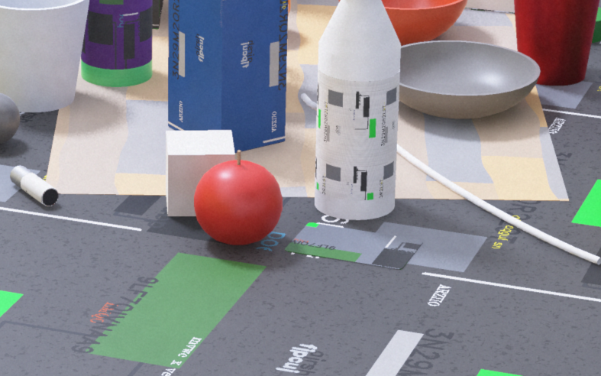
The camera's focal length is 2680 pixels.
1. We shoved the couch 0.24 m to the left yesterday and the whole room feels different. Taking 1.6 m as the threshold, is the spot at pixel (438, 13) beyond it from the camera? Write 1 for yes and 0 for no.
1
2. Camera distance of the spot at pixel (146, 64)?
about 2.17 m
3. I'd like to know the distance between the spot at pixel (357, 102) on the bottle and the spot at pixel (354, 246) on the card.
about 0.1 m
